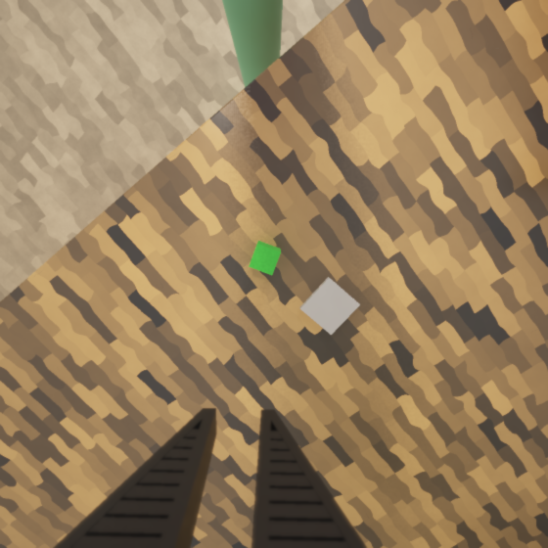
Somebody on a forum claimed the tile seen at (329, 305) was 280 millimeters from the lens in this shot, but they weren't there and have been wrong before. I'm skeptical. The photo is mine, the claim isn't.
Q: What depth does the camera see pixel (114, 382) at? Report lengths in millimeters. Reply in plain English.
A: The range from the camera to pixel (114, 382) is 467 millimeters.
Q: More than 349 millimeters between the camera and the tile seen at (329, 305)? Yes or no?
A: Yes
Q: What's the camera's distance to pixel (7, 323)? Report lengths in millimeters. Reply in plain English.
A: Pixel (7, 323) is at a depth of 448 millimeters.
